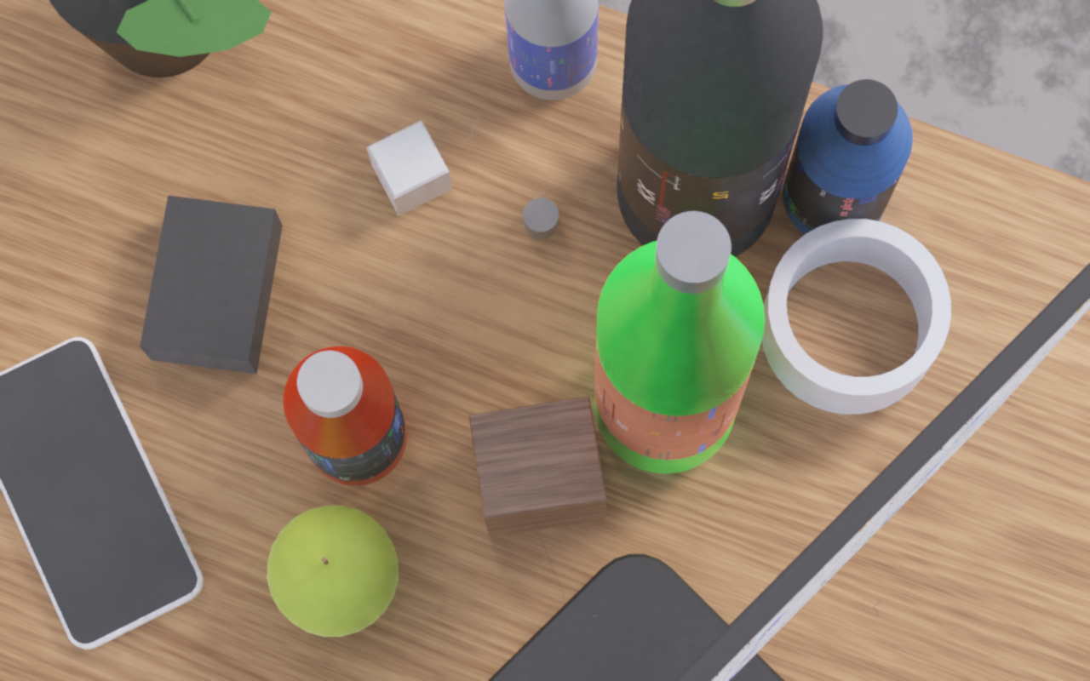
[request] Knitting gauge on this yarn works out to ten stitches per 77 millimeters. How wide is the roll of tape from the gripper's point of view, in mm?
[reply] 94 millimeters, roughly.
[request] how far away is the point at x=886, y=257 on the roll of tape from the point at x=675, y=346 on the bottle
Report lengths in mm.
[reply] About 252 millimeters.
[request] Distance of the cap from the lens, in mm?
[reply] 1169 millimeters from the camera.
